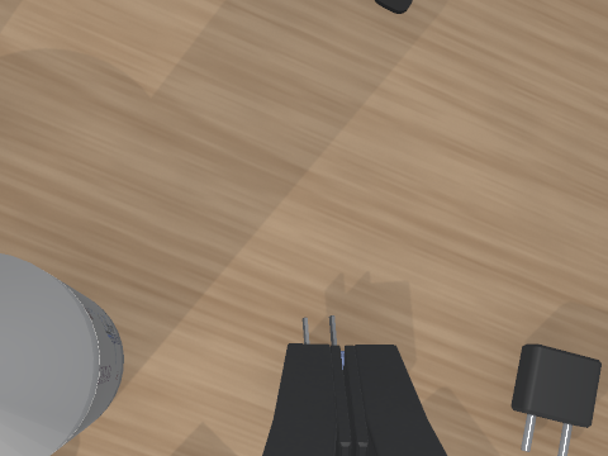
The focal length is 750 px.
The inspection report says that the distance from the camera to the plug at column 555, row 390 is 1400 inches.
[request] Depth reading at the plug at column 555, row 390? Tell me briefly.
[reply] It looks closer to 13.9 inches, so I'd double-check that 1400 inches.
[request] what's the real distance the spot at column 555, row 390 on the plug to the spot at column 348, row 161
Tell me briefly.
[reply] My estimate is 5.8 inches.
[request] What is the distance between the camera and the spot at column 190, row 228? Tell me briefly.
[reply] 14 inches from the camera.
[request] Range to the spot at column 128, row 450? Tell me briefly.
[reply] Its depth is about 13.2 inches.
